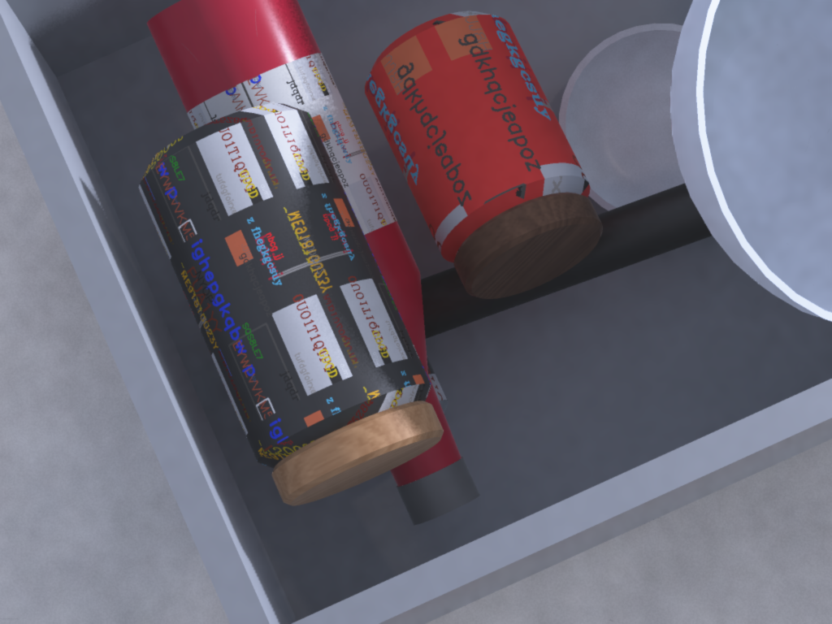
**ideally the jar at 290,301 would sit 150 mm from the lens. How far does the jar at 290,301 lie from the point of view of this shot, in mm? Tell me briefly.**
1031 mm.

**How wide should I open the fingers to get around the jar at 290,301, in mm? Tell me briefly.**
About 71 mm.

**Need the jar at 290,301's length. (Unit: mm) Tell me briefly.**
148 mm.

